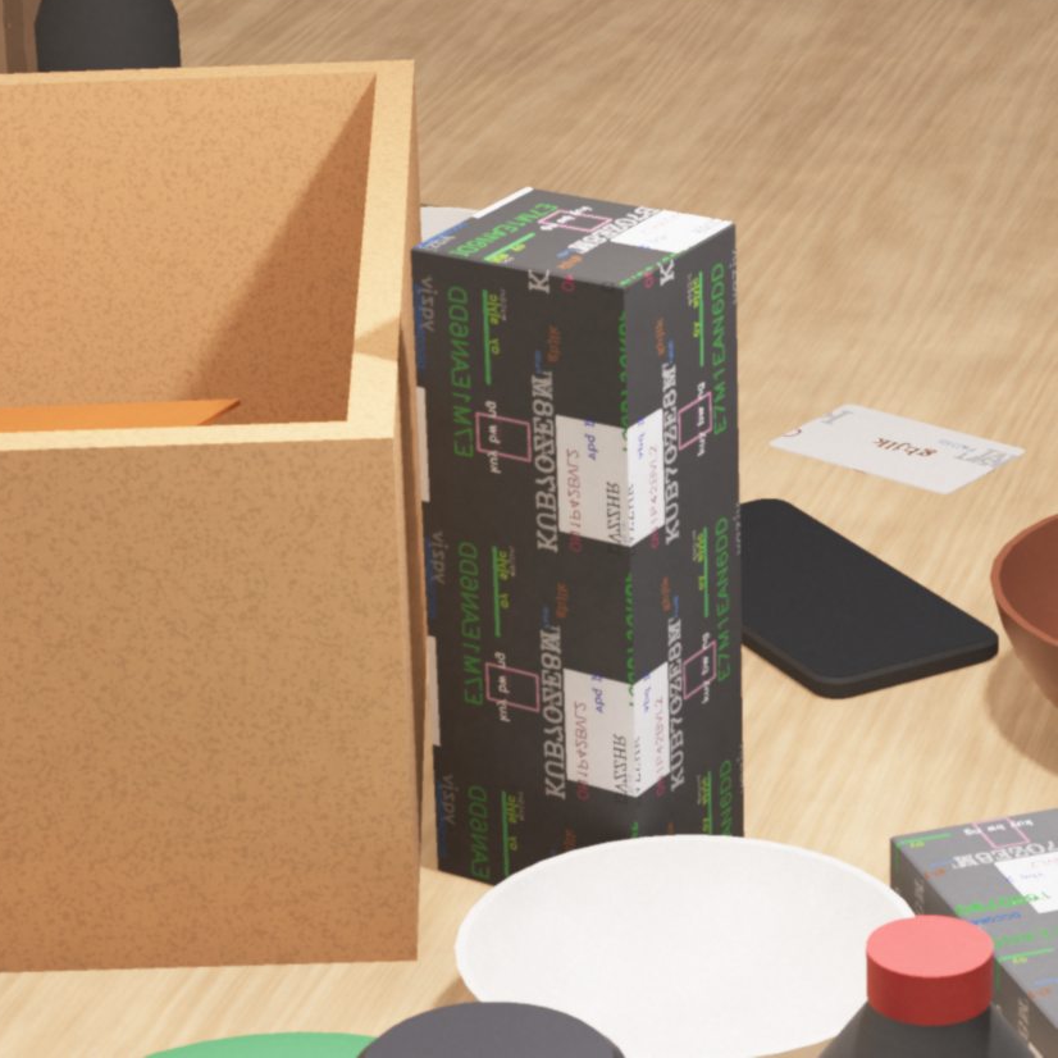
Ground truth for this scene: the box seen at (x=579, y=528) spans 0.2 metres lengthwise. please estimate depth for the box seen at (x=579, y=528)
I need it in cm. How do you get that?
Real size ≈ 20.0 cm (from the question)
Edges: (571, 195), (599, 844)
Size in pixels = √((599 − 571)² + (844 − 195)²) = 650 px
Focal length ≈ 4190 px
Distance = focal length × real size ÷ size in pixels = 4190 × 20.0 ÷ 650 = 128.9 cm
